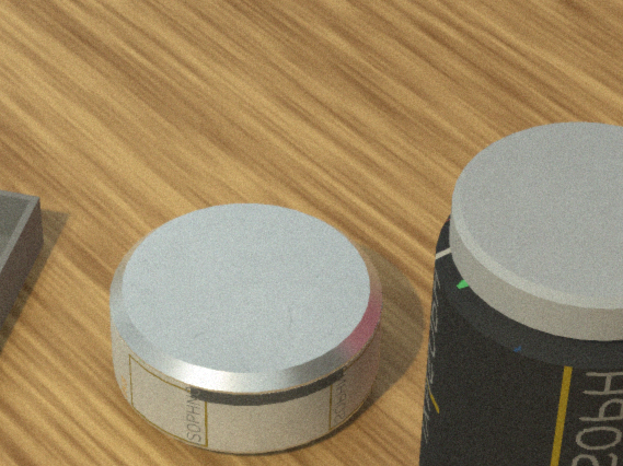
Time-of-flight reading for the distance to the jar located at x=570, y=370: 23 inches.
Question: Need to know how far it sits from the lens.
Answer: 23 inches

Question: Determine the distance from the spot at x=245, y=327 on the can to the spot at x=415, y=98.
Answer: 7.3 inches

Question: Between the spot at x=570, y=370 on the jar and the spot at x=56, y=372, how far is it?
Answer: 8.9 inches

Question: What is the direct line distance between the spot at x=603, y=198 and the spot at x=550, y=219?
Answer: 0.7 inches

